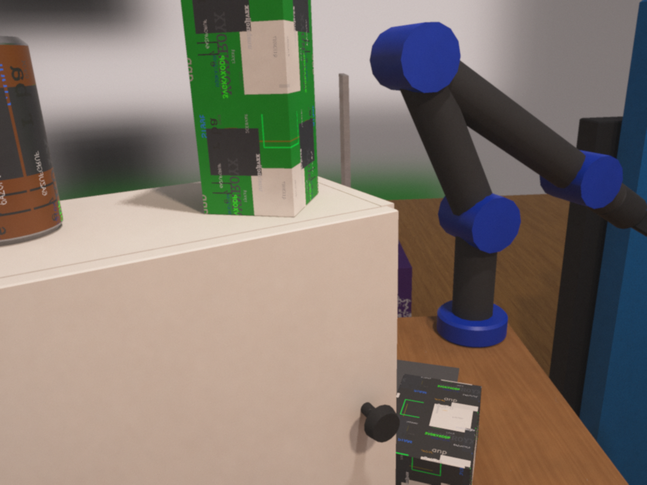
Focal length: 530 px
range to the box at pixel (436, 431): 52 centimeters
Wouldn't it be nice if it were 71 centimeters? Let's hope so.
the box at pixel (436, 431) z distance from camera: 52 centimeters
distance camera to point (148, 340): 31 centimeters
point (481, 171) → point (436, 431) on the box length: 36 centimeters
